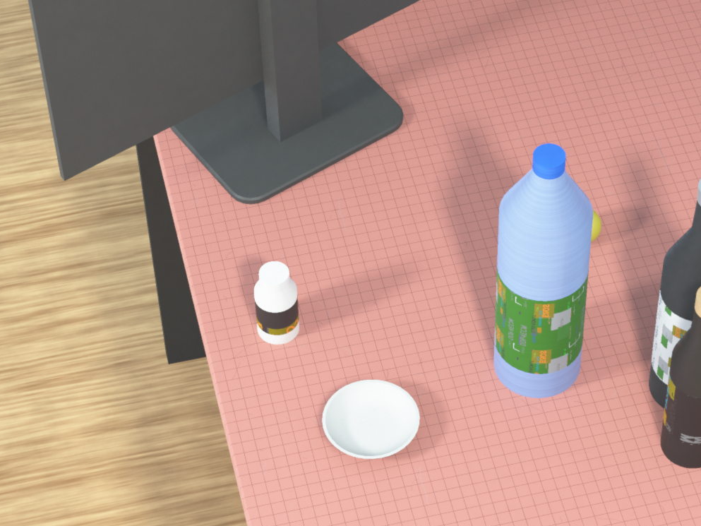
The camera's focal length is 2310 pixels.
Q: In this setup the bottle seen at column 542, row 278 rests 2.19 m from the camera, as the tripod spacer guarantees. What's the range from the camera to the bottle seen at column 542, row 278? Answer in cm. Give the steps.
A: Depth: about 219.0 cm (as stated)
There's nothing to calculate: the depth is 219.0 cm.
